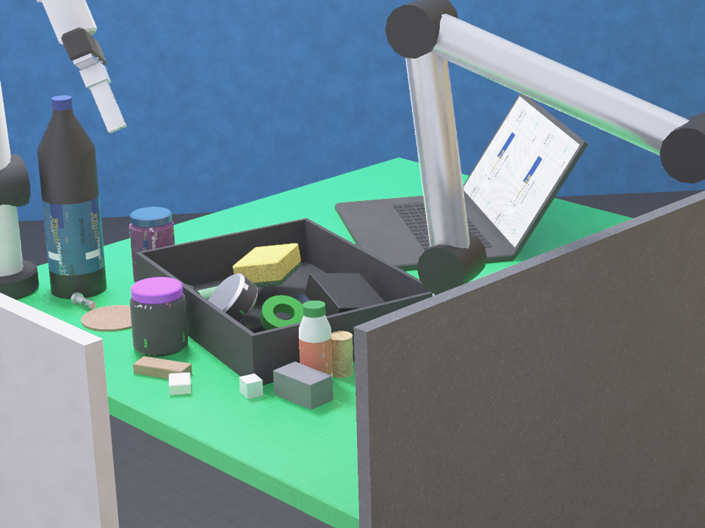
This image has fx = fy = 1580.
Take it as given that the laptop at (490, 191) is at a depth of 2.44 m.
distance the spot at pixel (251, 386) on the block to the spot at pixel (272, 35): 3.12 m
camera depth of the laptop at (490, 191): 2.44 m
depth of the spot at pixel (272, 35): 4.85 m
